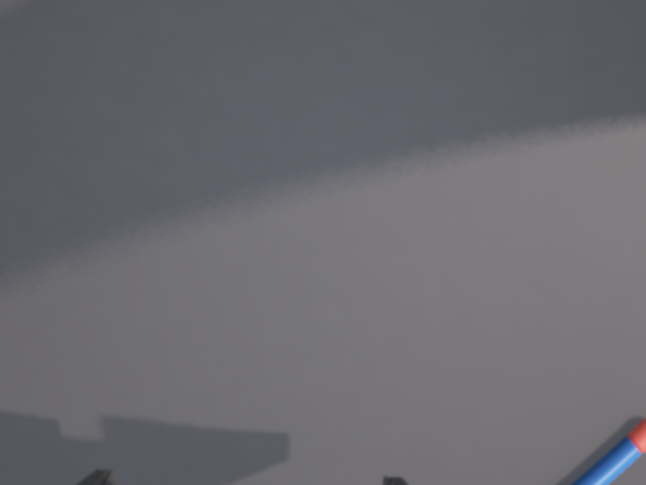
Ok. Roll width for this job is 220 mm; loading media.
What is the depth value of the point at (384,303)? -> Around 133 mm.
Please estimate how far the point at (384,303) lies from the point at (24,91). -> Straight line: 112 mm.
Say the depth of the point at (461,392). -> Its depth is about 139 mm.
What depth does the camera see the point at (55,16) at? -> Somewhere near 114 mm.
